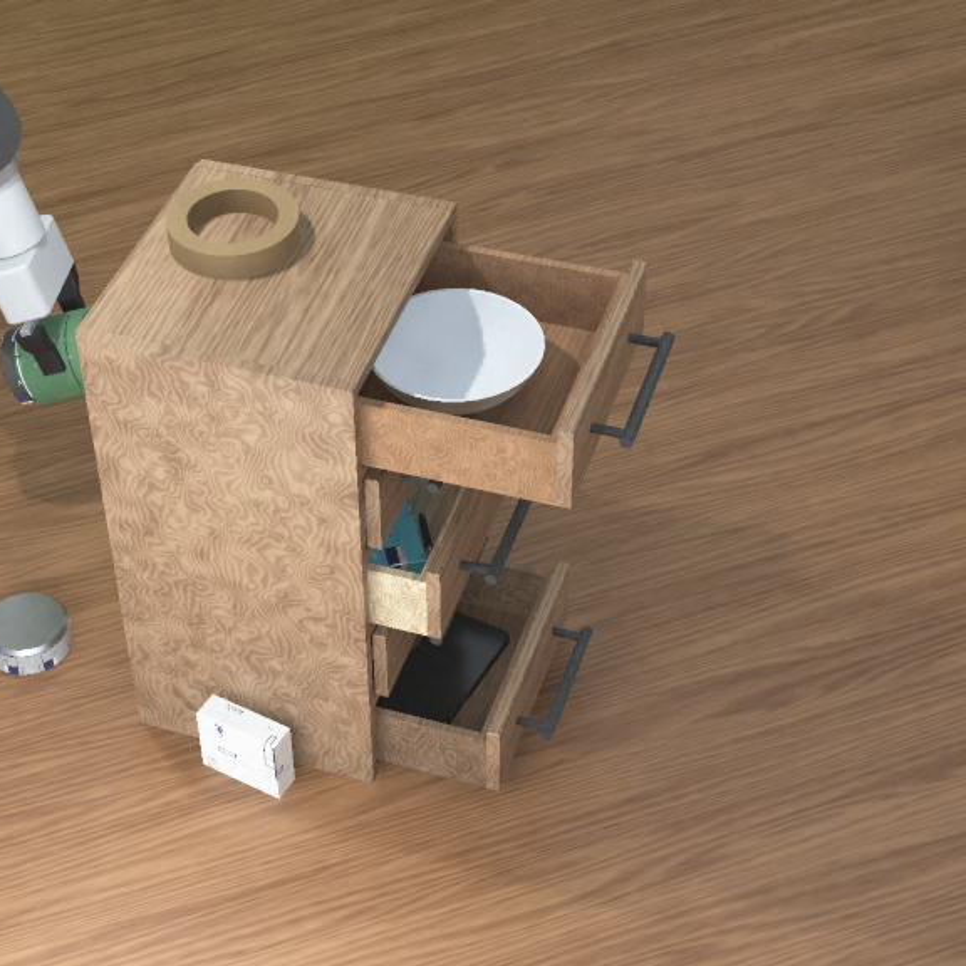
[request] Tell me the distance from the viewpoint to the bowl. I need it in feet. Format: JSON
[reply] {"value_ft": 5.7}
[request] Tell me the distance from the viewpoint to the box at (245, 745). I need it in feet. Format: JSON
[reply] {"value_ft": 6.2}
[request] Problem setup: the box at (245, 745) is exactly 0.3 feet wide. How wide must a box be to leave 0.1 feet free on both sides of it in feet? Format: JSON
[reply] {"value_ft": 0.5}
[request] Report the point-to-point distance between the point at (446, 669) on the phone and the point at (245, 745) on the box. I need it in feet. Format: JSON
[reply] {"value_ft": 0.7}
